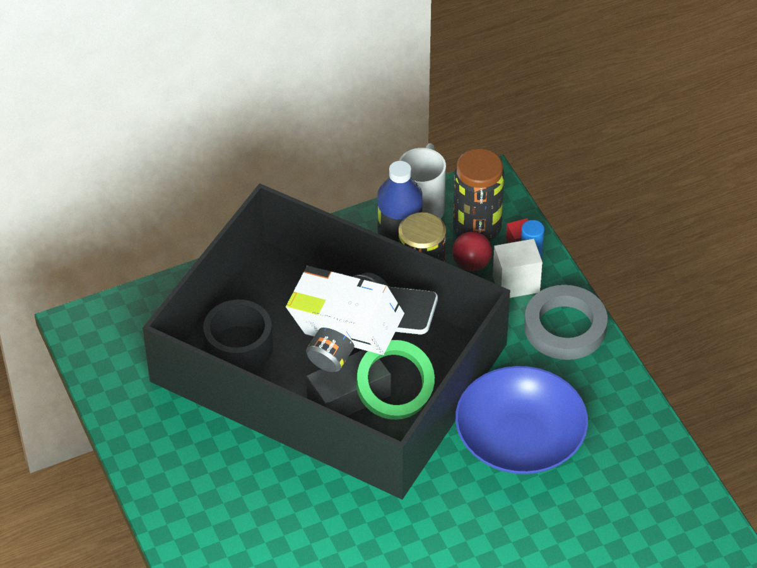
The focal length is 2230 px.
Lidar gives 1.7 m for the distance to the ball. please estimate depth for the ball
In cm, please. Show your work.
Depth = 170.0 cm (given)
Answer: 170.0 cm
